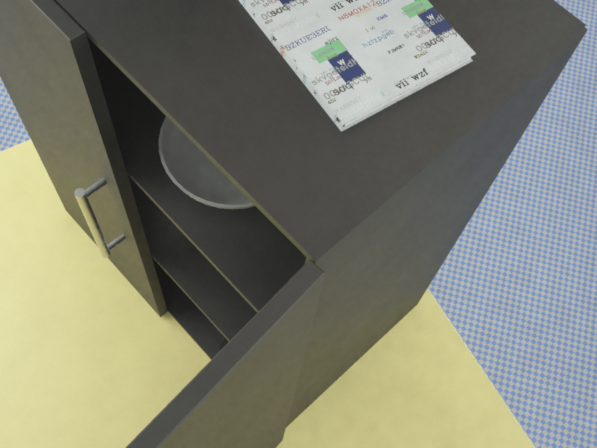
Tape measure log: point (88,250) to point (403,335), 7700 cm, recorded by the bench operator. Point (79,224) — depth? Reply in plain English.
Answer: I'd estimate 118.2 cm.
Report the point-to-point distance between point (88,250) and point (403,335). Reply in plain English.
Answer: It looks closer to 51.4 cm, so I'd double-check that 7700 cm.
